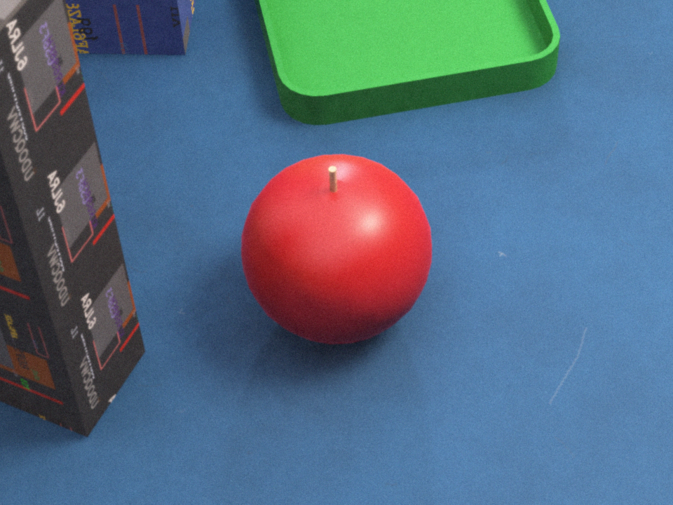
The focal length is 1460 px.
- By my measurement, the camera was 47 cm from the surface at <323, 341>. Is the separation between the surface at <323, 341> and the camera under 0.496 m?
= yes
